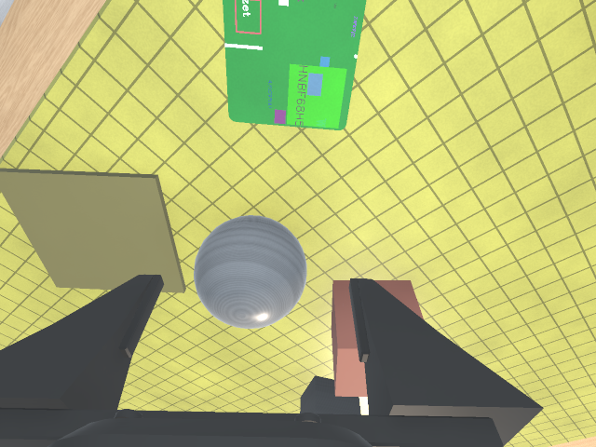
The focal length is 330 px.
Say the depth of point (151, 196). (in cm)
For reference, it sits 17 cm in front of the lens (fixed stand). 17 centimetres.
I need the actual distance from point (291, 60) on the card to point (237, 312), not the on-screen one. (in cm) 10.8 centimetres.
